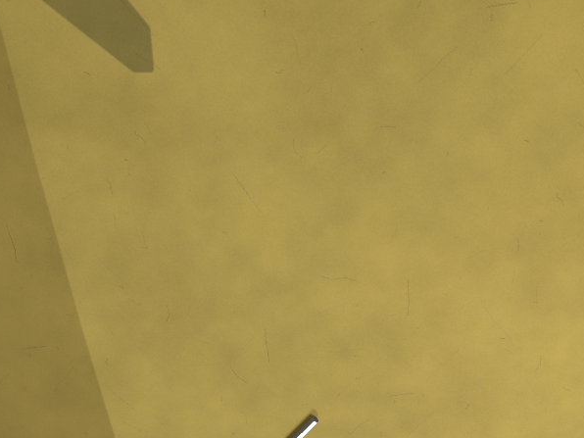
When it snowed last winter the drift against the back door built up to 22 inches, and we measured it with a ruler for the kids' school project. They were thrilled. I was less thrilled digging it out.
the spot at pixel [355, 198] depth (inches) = 9.2
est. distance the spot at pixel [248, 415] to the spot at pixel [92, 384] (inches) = 3.6
